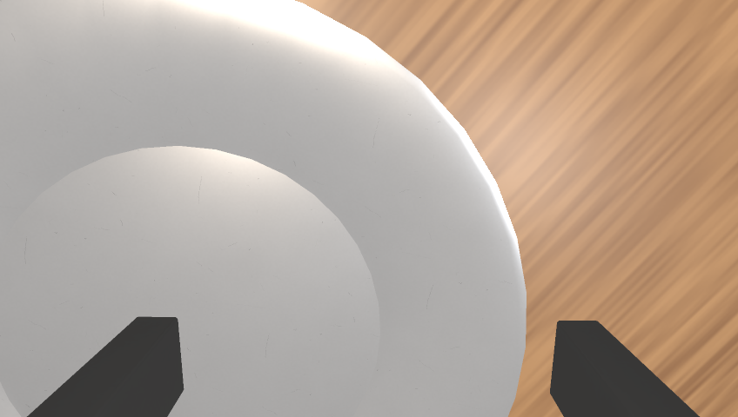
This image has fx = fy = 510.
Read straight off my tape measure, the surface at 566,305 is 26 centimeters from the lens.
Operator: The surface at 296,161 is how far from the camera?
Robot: 22 centimeters.
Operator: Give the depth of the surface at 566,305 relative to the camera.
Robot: 26 centimeters.
